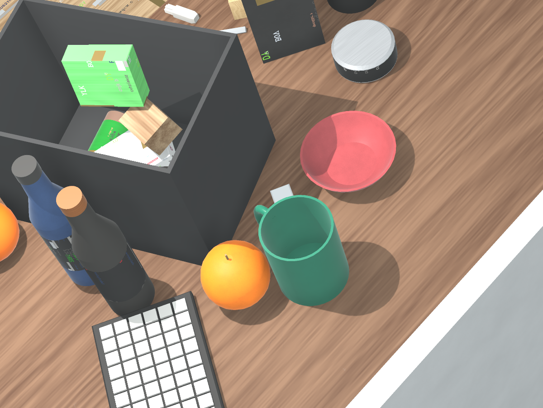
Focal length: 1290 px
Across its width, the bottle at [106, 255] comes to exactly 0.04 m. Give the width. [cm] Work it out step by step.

Actual size: about 4.0 cm (from the question)
No estimate is needed, so the answer is 4.0 cm.
